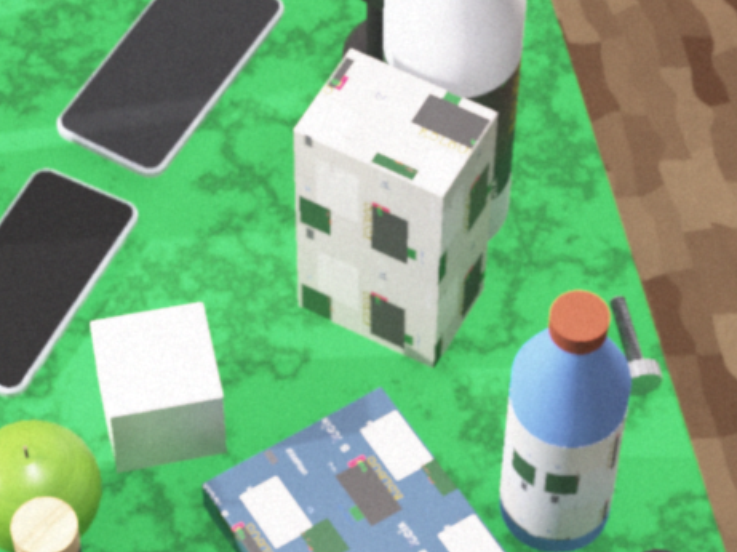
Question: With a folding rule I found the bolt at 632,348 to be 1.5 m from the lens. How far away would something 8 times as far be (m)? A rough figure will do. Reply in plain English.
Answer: Going by the figure you gave, it's 12 m.

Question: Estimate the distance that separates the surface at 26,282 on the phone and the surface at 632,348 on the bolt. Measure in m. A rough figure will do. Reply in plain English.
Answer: 0.3 m

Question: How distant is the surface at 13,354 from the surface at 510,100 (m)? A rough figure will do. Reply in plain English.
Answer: 0.3 m

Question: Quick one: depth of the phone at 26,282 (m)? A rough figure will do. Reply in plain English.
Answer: 1.5 m from the camera.

